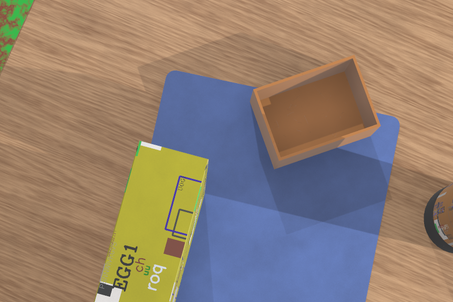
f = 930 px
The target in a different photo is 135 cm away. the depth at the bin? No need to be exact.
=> 103 cm
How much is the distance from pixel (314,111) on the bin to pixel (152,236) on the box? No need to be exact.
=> 32 cm
